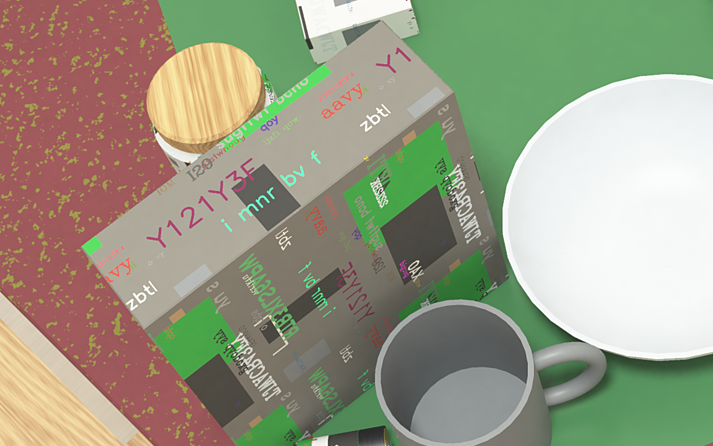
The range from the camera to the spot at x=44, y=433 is 79.6 inches.
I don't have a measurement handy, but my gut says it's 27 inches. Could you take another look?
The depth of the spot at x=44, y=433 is 79.6 inches.
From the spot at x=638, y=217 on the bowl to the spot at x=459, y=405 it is 6 inches.
